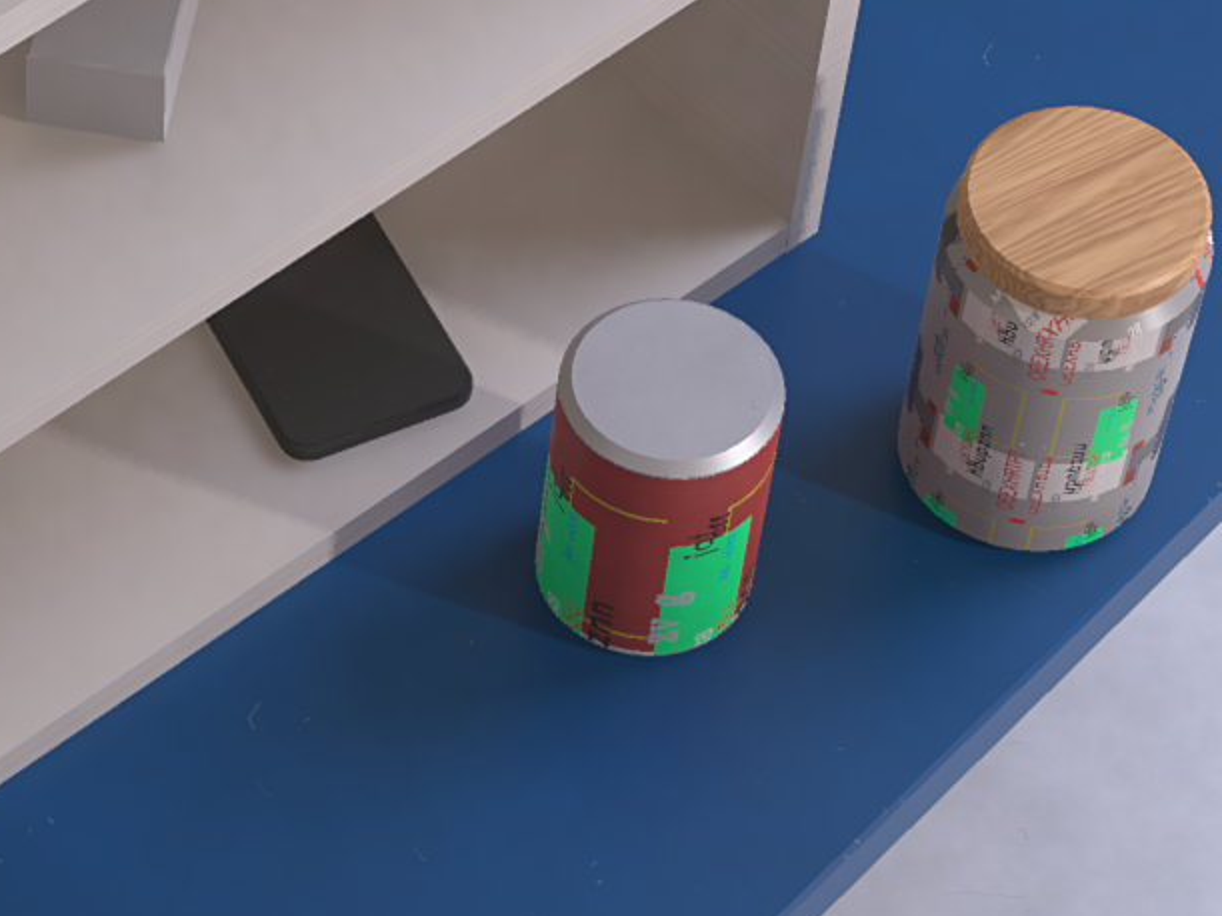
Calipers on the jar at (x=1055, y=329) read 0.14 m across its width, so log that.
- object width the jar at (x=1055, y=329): 0.14 m.
